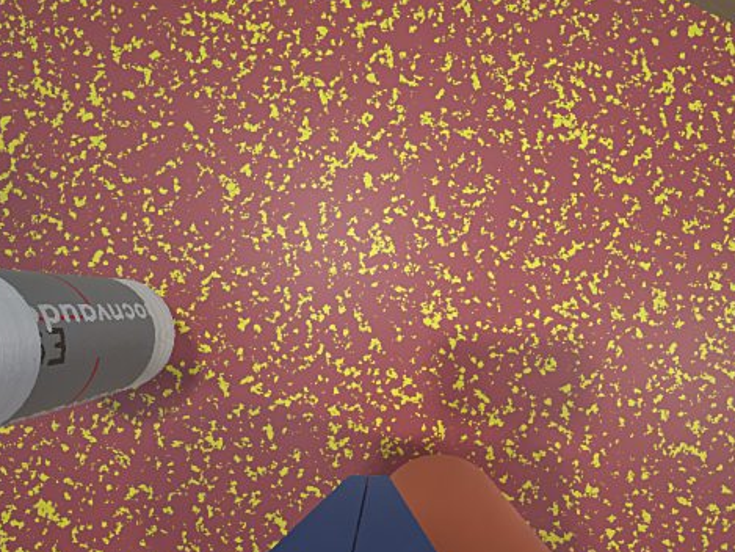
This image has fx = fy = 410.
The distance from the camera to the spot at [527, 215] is 8 inches.
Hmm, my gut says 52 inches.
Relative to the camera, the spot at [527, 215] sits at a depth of 8 inches.
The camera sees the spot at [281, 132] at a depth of 8 inches.
